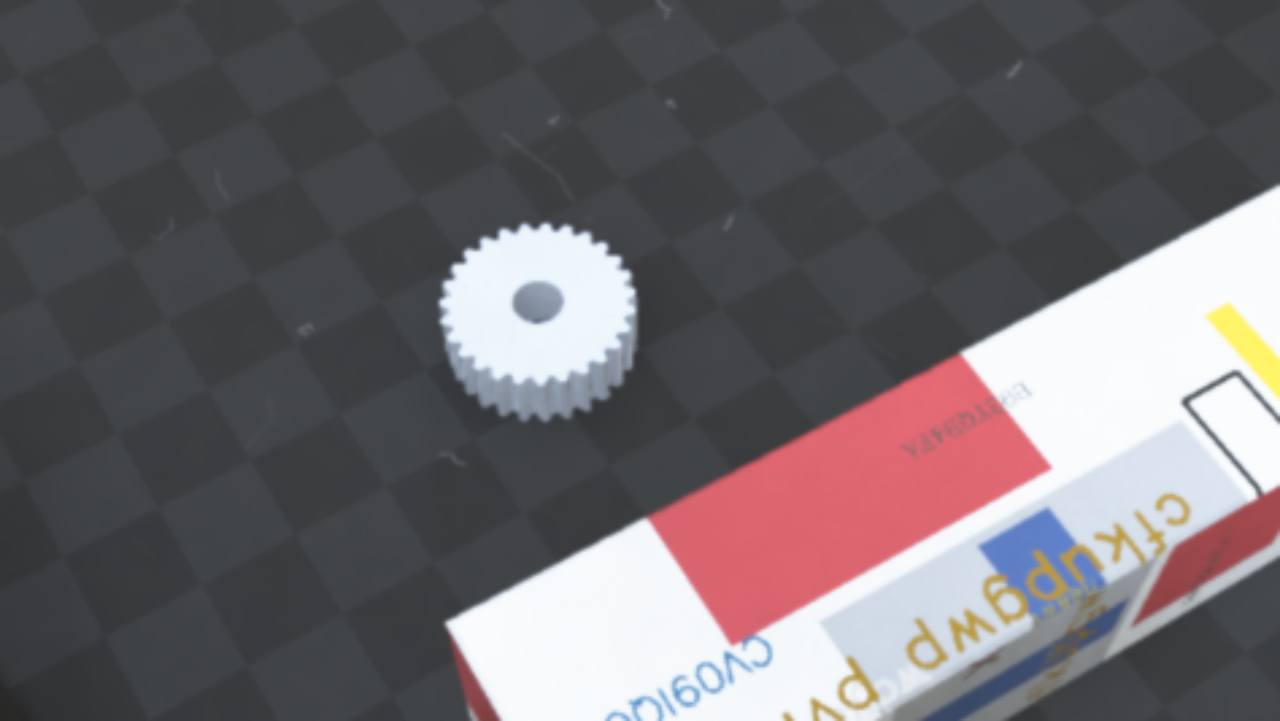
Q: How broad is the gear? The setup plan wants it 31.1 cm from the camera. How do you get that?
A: Distance ≈ 31.5 cm
Edge pixels: (444, 322), (635, 322)
Size in pixels = 635 - 444 = 191 px
Focal length ≈ 1780 px
Real size = distance × size in pixels / focal length = 31.5 × 191 / 1780 = 3.4 cm
